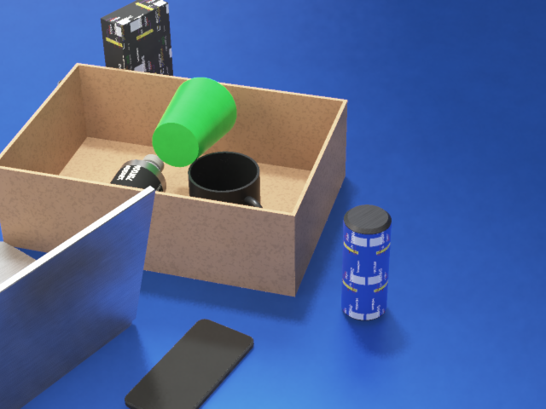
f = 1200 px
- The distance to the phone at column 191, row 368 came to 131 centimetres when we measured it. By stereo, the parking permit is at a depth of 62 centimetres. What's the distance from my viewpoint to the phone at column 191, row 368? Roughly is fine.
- 131 centimetres from the camera.
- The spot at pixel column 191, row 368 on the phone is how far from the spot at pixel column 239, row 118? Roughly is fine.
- 42 centimetres
